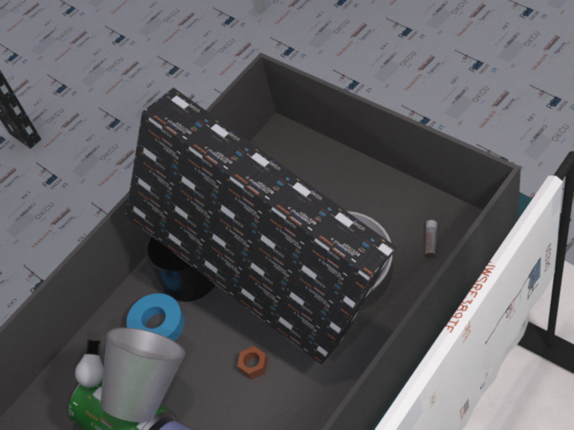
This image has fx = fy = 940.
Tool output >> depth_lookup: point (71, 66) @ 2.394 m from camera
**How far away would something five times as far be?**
11.97 m

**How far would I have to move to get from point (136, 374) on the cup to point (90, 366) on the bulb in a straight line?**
0.084 m

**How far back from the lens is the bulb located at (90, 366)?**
0.933 m

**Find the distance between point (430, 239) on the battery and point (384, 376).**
0.2 m

